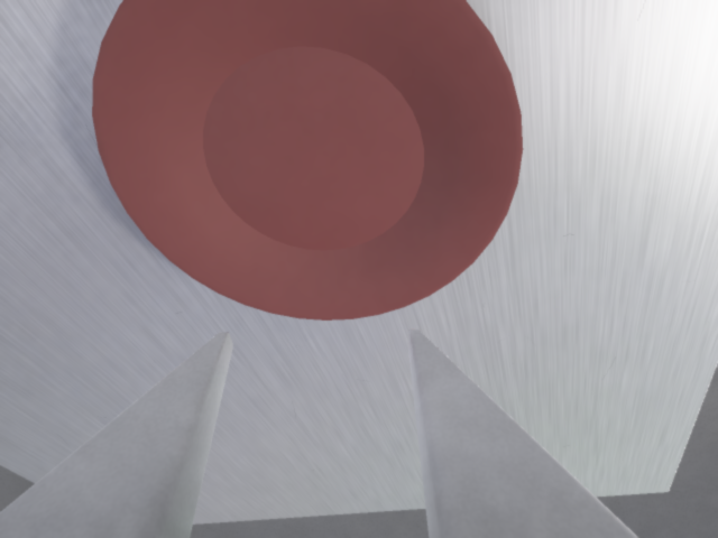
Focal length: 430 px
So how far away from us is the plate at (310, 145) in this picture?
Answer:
Approx. 202 mm
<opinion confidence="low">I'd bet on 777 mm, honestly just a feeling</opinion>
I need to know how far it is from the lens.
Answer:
Approx. 202 mm
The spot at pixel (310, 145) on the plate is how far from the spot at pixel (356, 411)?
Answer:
Approx. 244 mm
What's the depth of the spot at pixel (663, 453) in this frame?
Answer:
Approx. 391 mm
